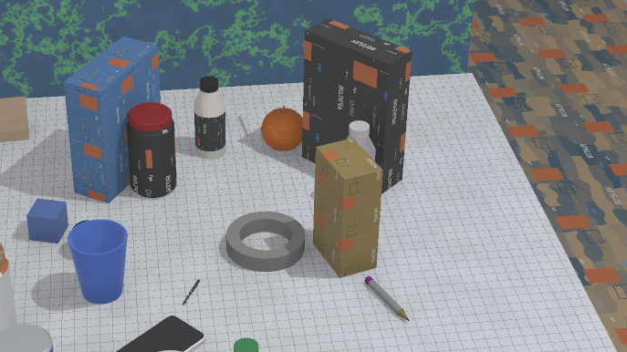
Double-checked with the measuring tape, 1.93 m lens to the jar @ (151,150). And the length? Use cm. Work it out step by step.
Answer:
Depth ≈ 193.0 cm (your figure)
Edges: (149, 102), (153, 197)
Apparent span = √((153 - 149)² + (197 - 102)²) = 95 px
Focal length ≈ 1270 px
Physical span = depth · apparent span / focal length = 193.0 · 95 / 1270 = 14.4 cm
